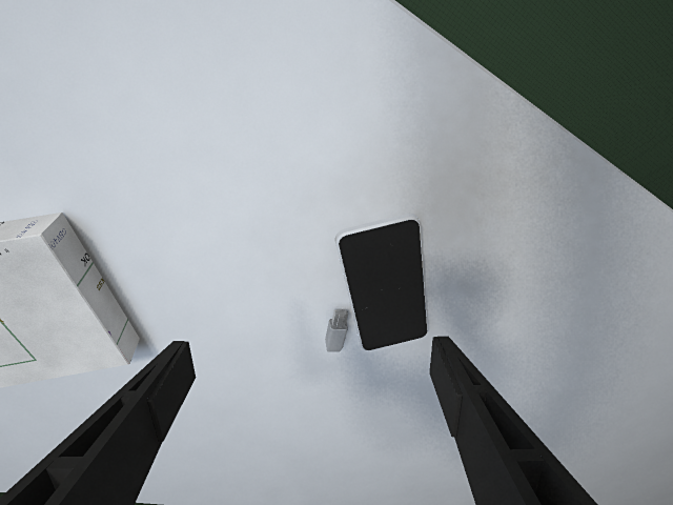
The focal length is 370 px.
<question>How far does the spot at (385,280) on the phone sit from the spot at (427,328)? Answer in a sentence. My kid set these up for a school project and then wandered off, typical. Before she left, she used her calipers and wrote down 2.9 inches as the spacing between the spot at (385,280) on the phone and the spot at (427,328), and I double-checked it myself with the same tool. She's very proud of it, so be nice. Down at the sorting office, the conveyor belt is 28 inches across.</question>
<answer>Measured point to point, the spot at (385,280) on the phone and the spot at (427,328) are 2.9 inches apart.</answer>
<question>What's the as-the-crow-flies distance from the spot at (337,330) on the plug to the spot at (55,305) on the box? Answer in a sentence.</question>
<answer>The vector from the spot at (337,330) on the plug to the spot at (55,305) on the box has a length of 7.7 inches.</answer>
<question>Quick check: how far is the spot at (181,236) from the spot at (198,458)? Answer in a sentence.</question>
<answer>The distance from the spot at (181,236) to the spot at (198,458) is 11.3 inches.</answer>
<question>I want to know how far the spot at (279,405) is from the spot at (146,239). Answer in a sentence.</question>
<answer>The Euclidean distance from the spot at (279,405) to the spot at (146,239) measures 8.5 inches.</answer>
